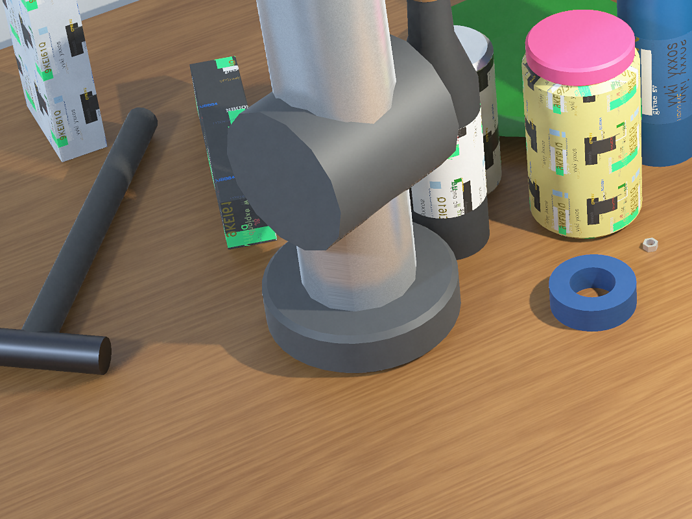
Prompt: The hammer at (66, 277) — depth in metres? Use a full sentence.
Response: Relative to the camera, the hammer at (66, 277) sits at a depth of 1.6 metres.

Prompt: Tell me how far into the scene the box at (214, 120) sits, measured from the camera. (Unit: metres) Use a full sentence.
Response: The distance from the camera to the box at (214, 120) is 1.69 metres.

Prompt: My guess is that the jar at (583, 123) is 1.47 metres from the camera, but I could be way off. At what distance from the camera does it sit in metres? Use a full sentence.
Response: The range from the camera to the jar at (583, 123) is 1.54 metres.

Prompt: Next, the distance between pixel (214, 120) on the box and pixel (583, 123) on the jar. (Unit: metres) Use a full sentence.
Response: The distance from pixel (214, 120) on the box to pixel (583, 123) on the jar is 0.31 metres.

